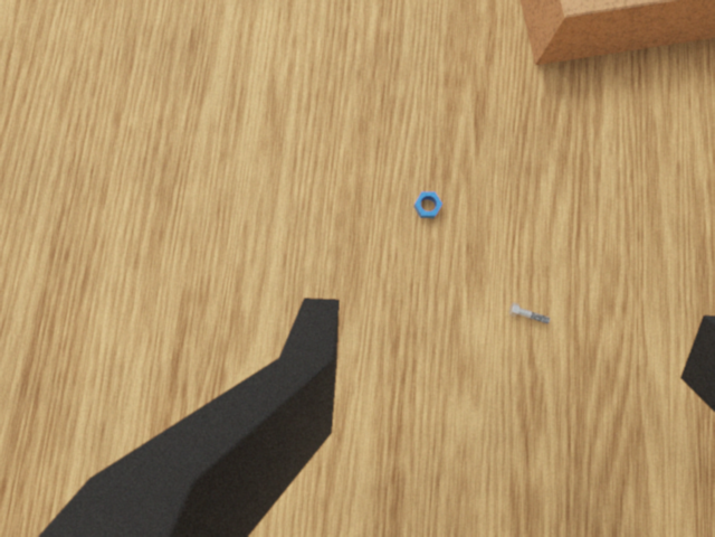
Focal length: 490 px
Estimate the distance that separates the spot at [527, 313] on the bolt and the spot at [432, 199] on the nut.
Approx. 3.1 inches
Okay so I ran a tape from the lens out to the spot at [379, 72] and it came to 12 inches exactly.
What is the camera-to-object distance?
12 inches
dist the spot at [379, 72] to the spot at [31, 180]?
Approx. 8.7 inches
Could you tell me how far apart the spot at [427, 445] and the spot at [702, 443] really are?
Approx. 6 inches
